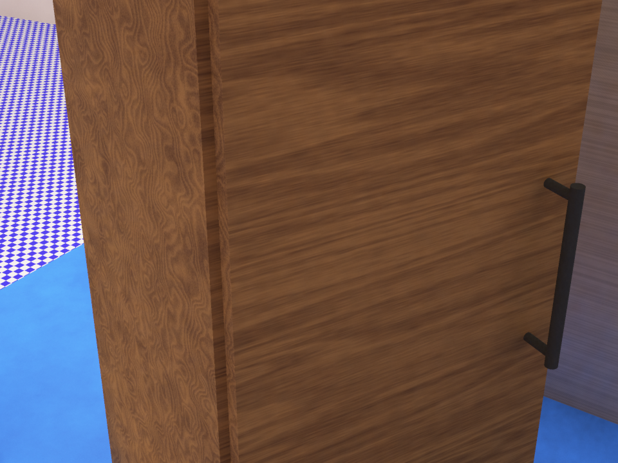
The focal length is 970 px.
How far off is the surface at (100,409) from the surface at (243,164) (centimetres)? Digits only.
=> 62.2
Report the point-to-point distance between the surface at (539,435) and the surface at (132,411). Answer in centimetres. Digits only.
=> 46.2
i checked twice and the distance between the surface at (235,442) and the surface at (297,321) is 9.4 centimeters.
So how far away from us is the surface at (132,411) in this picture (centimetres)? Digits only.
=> 83.5
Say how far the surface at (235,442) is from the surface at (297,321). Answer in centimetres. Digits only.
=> 9.4
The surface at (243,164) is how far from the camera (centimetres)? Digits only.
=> 54.8
